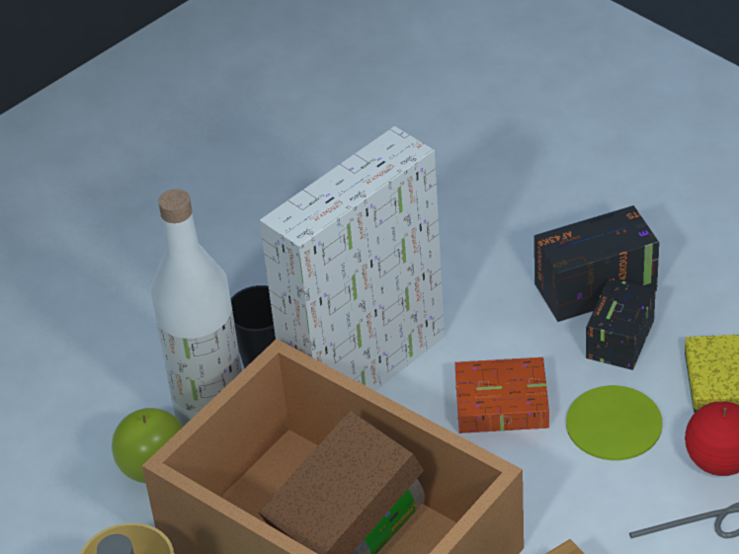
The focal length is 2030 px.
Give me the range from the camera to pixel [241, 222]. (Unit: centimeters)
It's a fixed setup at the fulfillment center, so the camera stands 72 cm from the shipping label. About 235 cm.
